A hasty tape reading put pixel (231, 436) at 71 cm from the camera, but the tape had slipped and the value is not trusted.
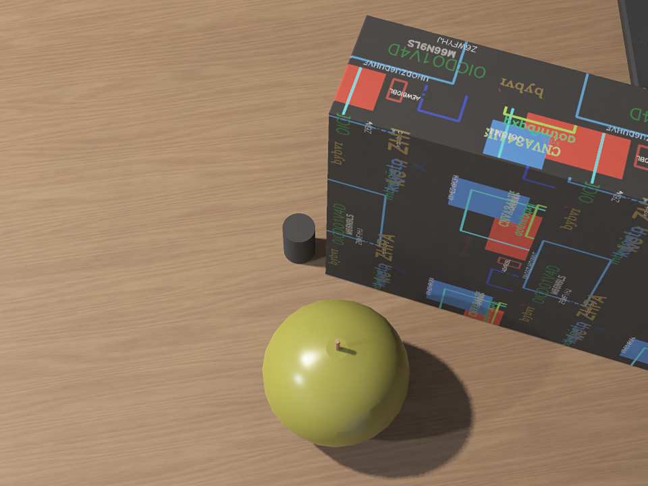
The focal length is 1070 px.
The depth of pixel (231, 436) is 58 cm.
